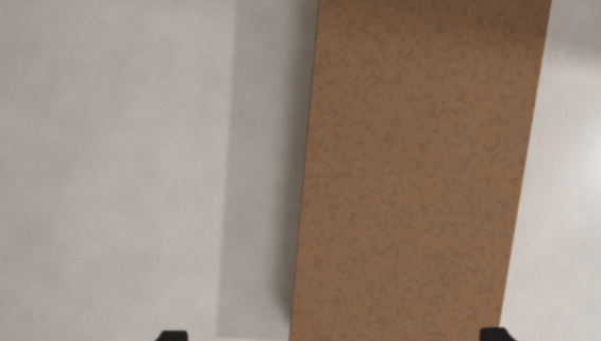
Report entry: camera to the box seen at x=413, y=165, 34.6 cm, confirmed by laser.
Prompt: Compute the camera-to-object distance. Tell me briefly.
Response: 34.6 cm.

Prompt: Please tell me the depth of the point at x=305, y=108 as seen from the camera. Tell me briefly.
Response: 38.7 cm.

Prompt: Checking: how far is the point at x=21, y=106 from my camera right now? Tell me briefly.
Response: Depth: 39.4 cm.

